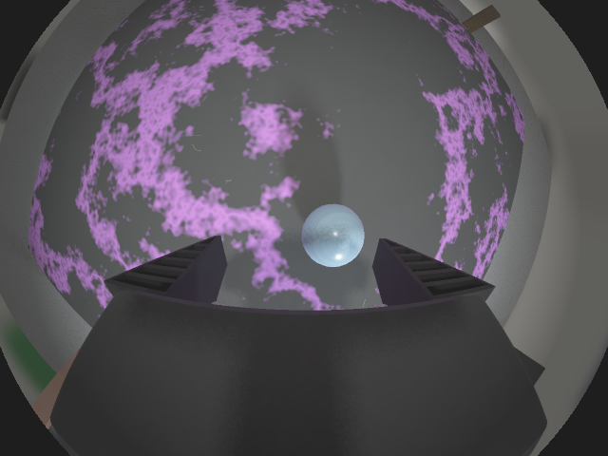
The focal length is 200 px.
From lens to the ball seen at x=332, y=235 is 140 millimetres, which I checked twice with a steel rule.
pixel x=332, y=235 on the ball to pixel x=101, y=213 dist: 244 millimetres.
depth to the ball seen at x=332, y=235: 140 millimetres.
